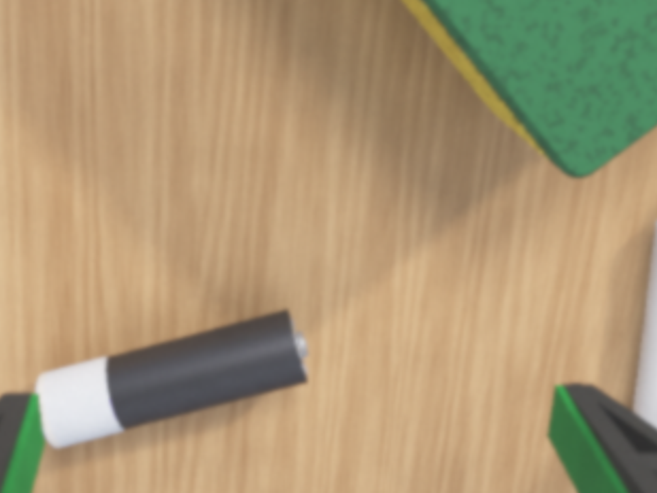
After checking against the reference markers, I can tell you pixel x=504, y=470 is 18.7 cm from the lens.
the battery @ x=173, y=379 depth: 15.3 cm
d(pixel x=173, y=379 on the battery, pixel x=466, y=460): 6.6 cm
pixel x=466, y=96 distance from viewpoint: 15.2 cm
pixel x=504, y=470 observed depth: 18.7 cm
